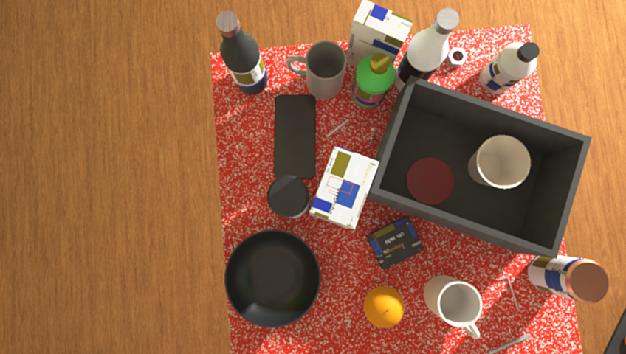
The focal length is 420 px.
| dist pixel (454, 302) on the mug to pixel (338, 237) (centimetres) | 24 |
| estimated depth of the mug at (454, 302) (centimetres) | 74 |
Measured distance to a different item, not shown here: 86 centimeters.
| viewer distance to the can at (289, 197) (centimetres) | 65 |
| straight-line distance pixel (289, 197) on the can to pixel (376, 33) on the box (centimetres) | 28 |
